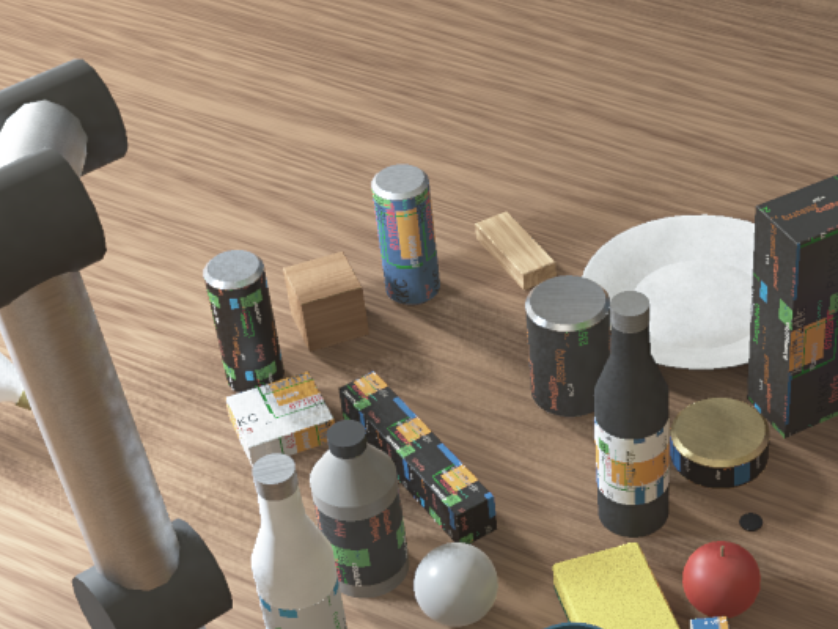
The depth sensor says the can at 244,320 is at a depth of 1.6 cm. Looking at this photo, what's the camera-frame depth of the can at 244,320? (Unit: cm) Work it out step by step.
1.6 cm can't be right, so I'll go by the picture.
Physical size: about 12.9 cm
Edge pixels: (229, 250), (259, 385)
Size in the image = sqrt((259 - 229)^2 + (385 - 250)^2) = 138 px
Focal length: about 1820 px
Depth = focal length * physical size / size in the image = 1820 * 12.9 / 138 = 170.1 cm
